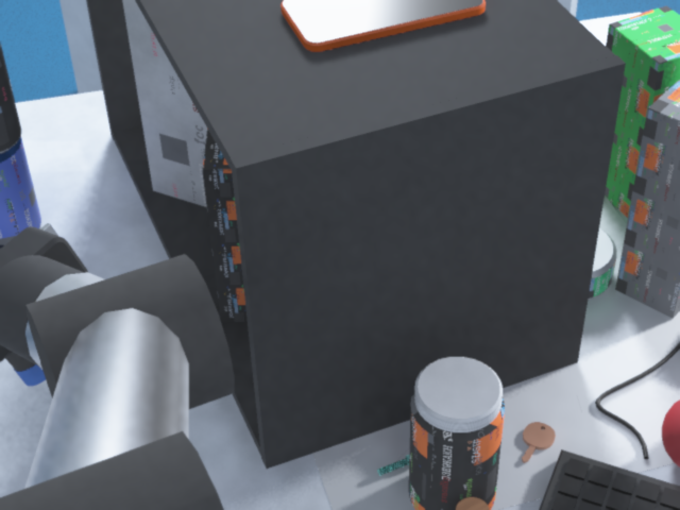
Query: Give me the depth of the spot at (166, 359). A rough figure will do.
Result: approx. 67 centimetres
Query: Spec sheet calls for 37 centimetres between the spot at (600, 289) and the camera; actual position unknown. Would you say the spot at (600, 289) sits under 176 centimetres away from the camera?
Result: yes
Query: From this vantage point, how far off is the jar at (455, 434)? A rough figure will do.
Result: approx. 88 centimetres
